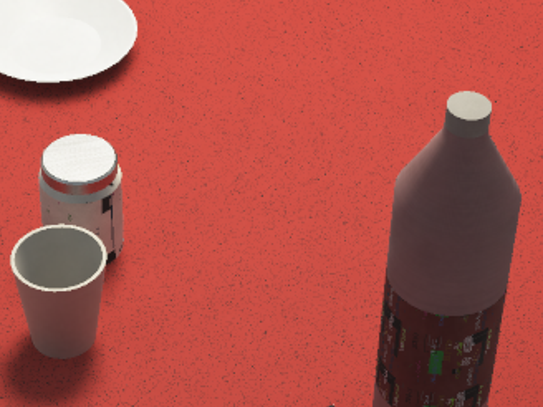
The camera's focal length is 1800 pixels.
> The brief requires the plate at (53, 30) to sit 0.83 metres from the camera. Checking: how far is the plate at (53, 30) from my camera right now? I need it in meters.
roughly 1.74 metres
